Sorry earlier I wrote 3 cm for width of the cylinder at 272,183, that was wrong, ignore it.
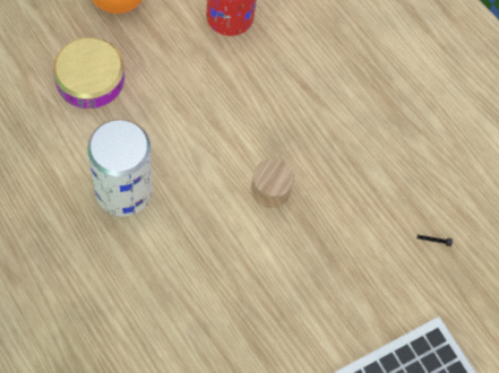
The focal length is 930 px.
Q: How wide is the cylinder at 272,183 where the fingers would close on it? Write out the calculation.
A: Distance: about 103.0 cm
Opposite edges: (253, 177), (291, 188)
Size in pixels = sqrt((291 - 253)^2 + (188 - 177)^2) = 40 px
True size = distance * size in pixels / focal length = 103.0 * 40 / 930 = 4.4 cm
